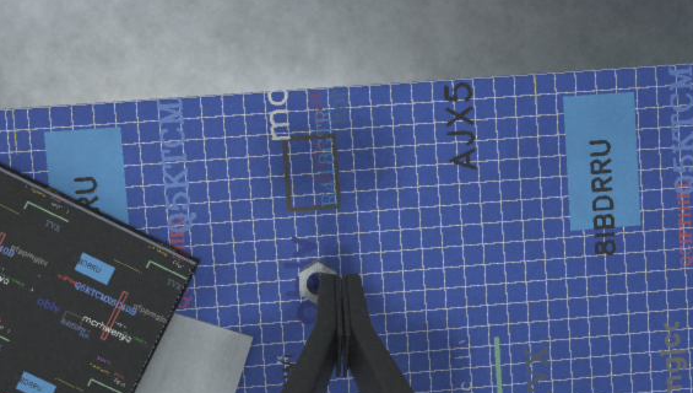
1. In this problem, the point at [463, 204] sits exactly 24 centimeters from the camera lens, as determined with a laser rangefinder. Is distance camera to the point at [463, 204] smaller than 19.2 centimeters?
no
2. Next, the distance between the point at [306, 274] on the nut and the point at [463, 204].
9.2 centimeters
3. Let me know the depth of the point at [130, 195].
22.4 centimeters
